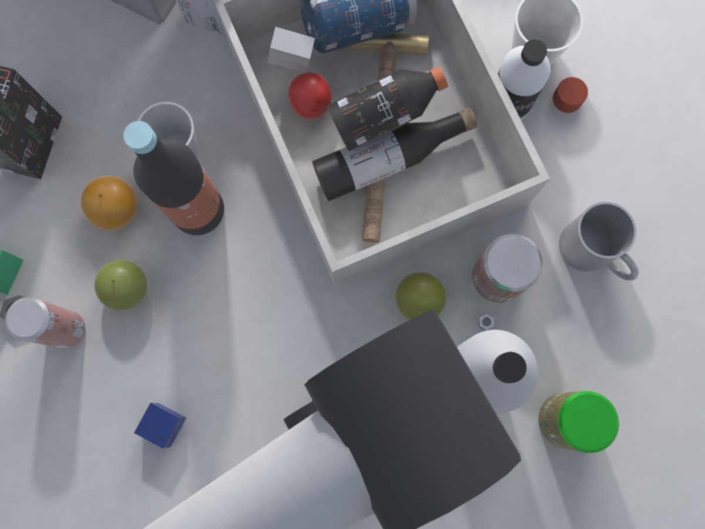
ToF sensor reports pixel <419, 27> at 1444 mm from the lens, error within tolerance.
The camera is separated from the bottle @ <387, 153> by 1314 mm.
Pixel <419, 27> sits 1444 mm from the camera.
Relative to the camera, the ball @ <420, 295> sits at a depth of 1266 mm.
